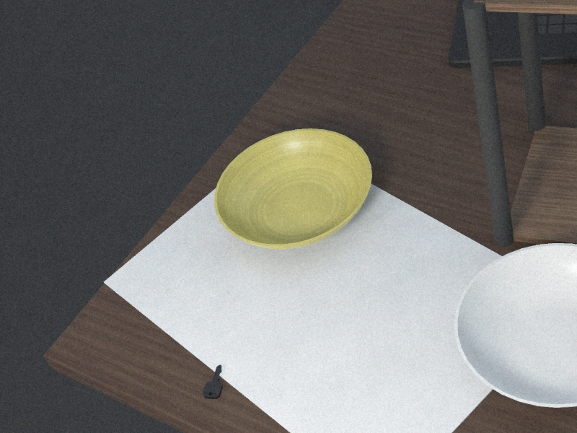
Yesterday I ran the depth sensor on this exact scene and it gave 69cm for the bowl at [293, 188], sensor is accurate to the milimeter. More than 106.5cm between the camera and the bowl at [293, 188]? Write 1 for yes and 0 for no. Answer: 0
